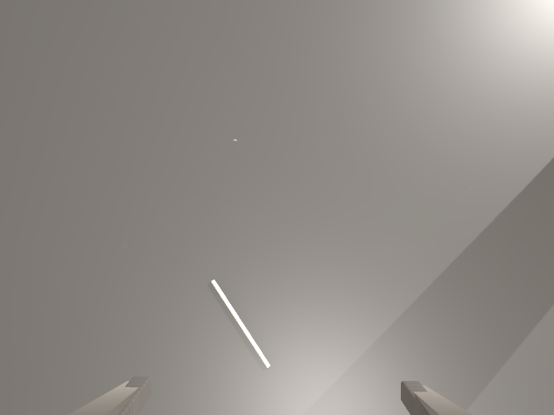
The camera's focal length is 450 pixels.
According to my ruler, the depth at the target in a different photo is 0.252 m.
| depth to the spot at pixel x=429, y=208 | 0.348 m |
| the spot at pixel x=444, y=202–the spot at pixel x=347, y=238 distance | 0.079 m |
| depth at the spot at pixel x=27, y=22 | 0.358 m |
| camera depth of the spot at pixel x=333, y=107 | 0.351 m |
